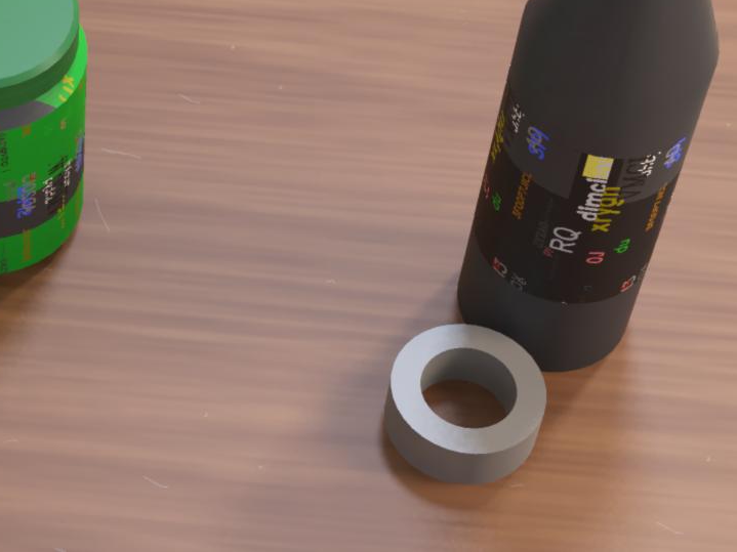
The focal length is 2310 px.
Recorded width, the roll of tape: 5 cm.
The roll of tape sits 74.6 cm from the camera.
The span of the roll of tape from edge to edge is 5 cm.
